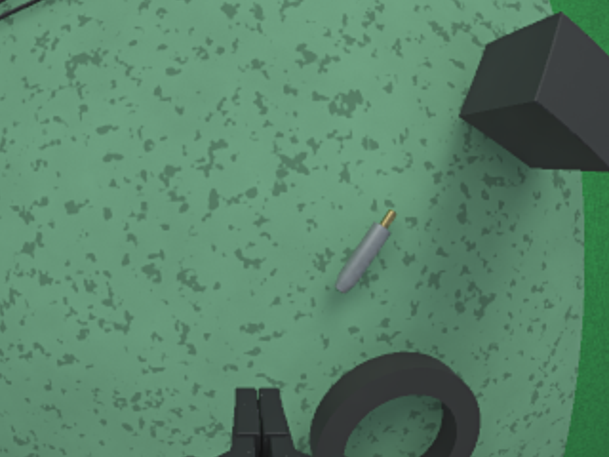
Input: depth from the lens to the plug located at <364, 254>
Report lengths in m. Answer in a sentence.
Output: The distance between the lens and the plug located at <364, 254> is 0.238 m.
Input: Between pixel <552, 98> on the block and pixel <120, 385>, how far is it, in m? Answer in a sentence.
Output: The segment joining pixel <552, 98> on the block and pixel <120, 385> has a length of 0.279 m.
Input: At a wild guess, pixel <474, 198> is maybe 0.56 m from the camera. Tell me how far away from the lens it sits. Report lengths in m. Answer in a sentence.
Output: The camera is separated from pixel <474, 198> by 0.257 m.
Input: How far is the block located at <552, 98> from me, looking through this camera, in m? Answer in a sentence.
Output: The block located at <552, 98> is at a depth of 0.177 m.
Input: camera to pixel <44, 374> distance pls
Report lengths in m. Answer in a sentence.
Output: The scene depth at pixel <44, 374> is 0.227 m.
